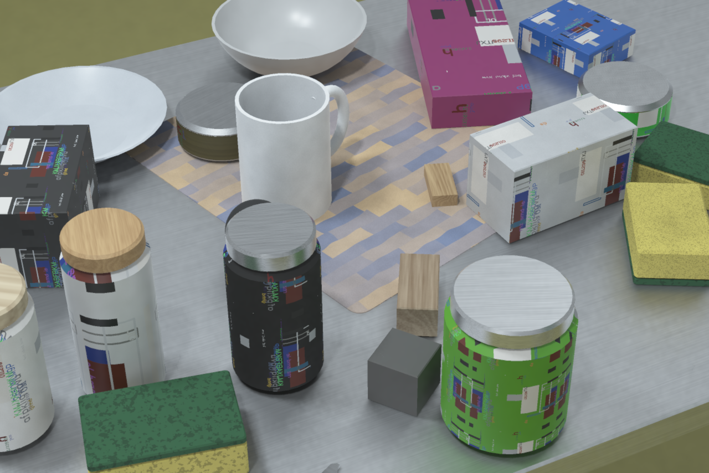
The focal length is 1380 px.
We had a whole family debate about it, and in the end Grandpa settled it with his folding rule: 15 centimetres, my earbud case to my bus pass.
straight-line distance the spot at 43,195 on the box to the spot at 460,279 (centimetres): 34.3
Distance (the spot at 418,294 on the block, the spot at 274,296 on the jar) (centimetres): 14.3
